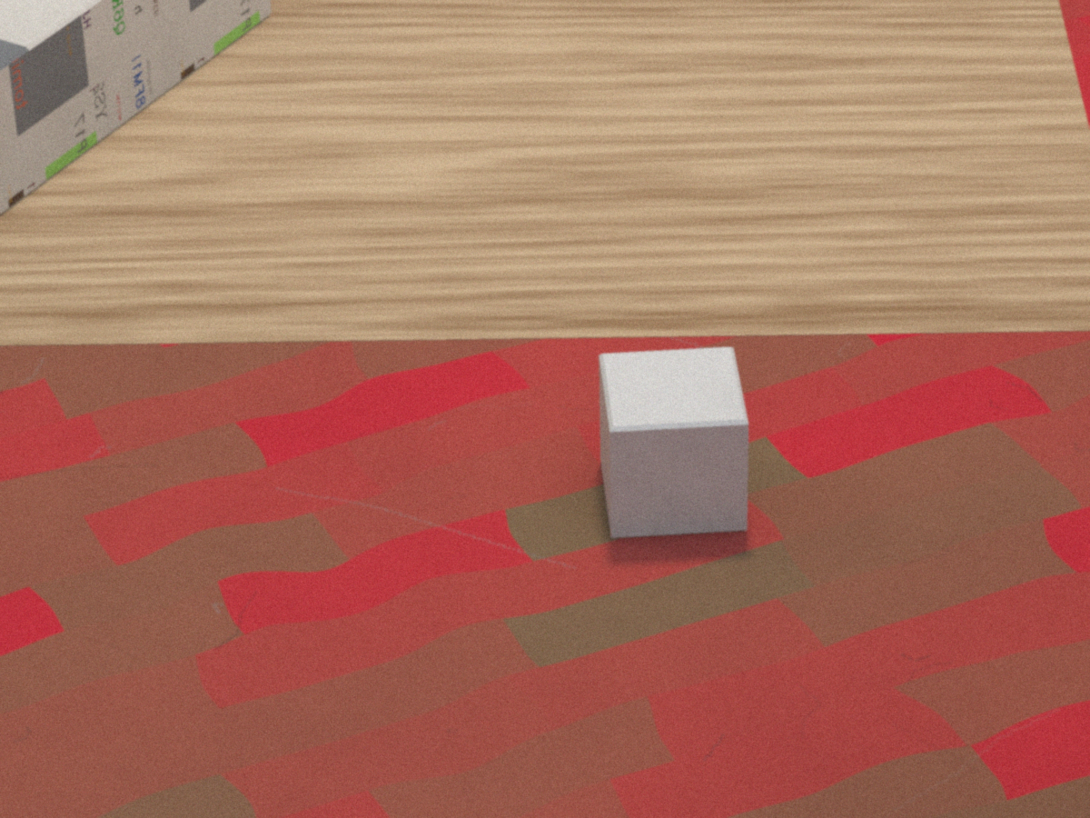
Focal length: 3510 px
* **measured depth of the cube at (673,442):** 0.711 m
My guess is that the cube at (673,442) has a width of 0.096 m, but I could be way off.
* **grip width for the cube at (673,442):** 0.03 m
